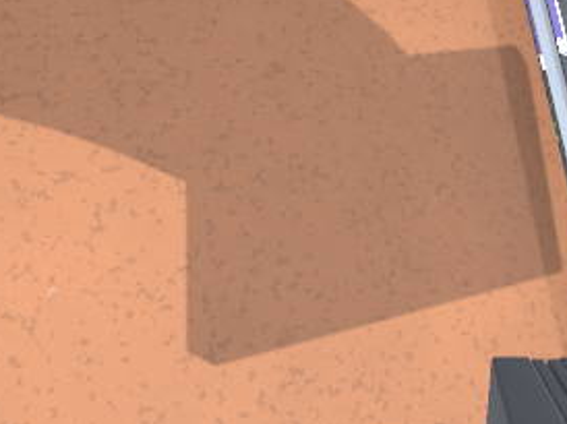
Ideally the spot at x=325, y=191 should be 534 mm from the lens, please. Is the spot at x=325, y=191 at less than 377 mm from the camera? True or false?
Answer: True.
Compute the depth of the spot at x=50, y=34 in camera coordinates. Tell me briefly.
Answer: The scene depth at the spot at x=50, y=34 is 178 mm.
